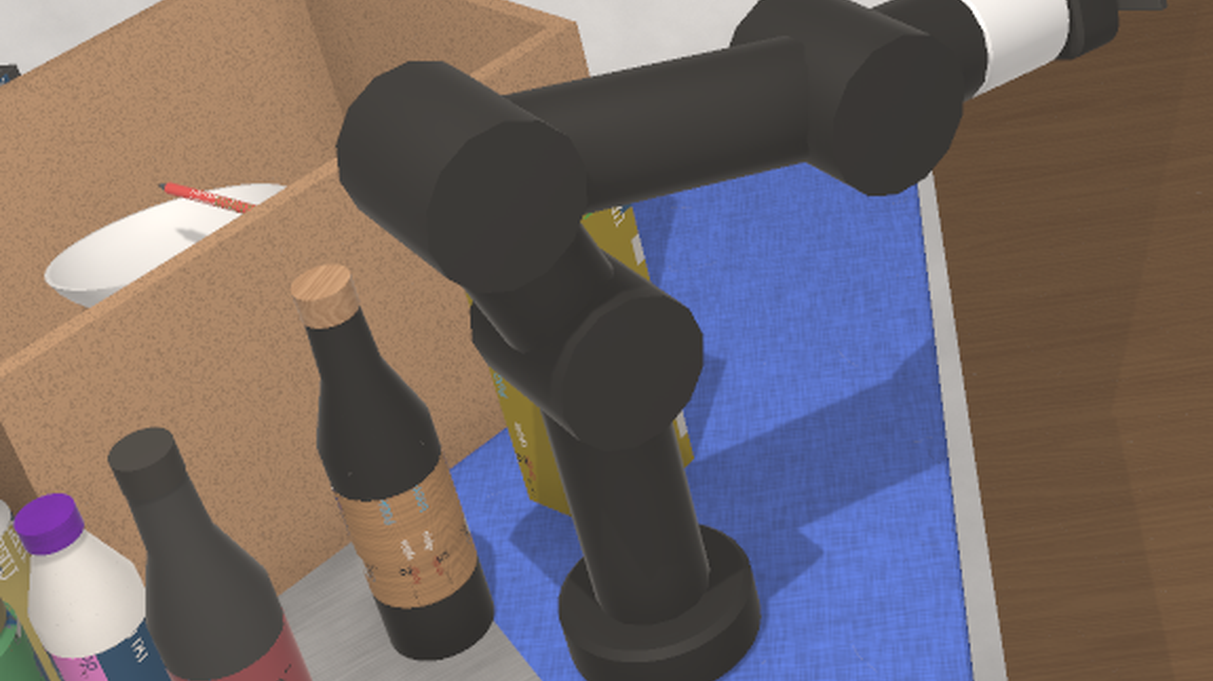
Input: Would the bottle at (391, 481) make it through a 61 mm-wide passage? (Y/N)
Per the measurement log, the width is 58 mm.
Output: Y
